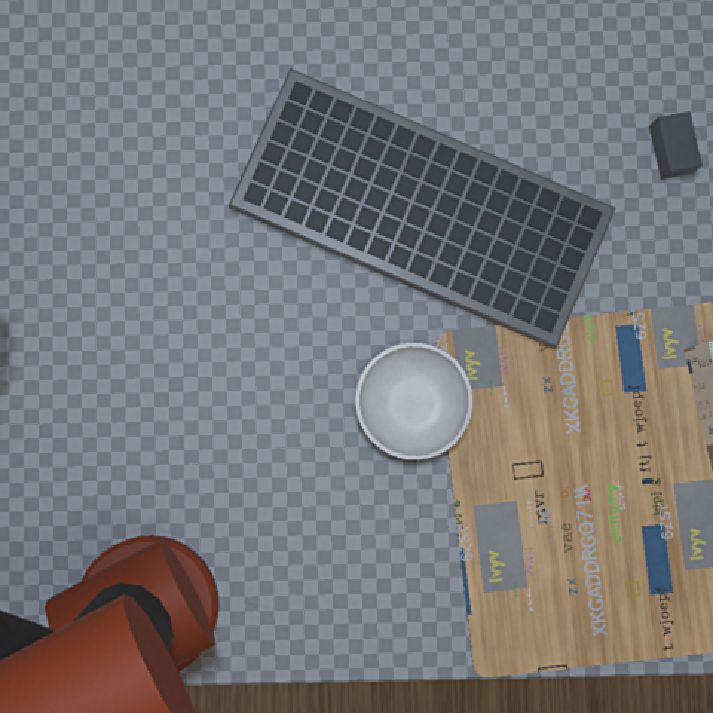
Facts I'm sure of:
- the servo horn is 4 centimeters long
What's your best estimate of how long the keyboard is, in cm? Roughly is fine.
30 centimeters.
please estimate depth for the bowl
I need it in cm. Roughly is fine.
Approximately 107 centimeters.
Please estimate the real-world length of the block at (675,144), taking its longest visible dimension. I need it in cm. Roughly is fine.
It measures roughly 5 centimeters.
